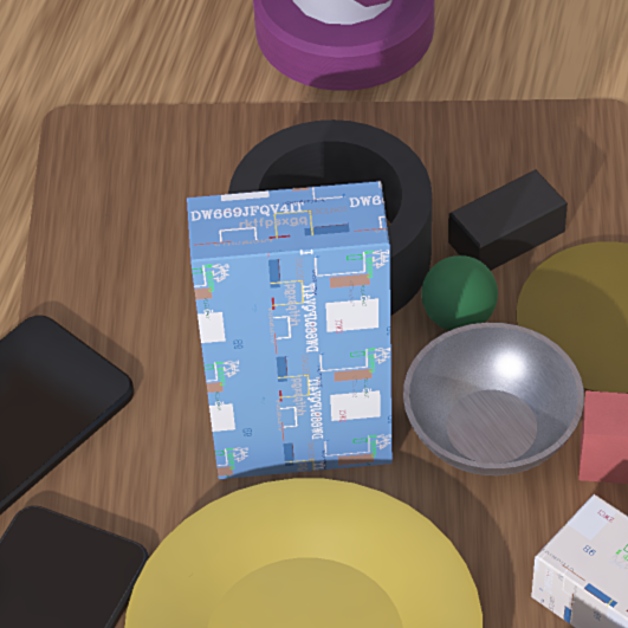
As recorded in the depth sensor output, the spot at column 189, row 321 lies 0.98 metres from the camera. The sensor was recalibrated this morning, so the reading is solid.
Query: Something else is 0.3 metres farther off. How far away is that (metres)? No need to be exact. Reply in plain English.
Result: Going by the figure you gave, it's 1.28 metres.
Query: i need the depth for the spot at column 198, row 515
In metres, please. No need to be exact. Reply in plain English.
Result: It's 0.9 metres away.
